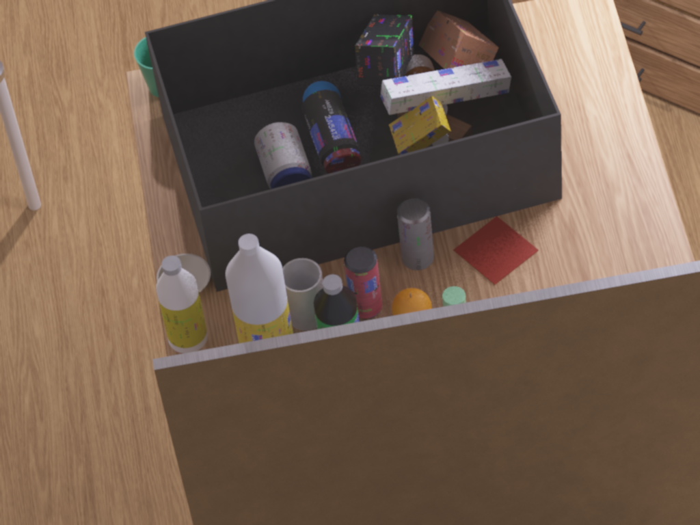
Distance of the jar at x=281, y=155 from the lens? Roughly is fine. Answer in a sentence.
Measured from the camera, the jar at x=281, y=155 is 4.1 metres away.
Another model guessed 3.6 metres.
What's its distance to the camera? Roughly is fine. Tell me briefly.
The camera depth at the jar at x=281, y=155 is 4.1 metres.
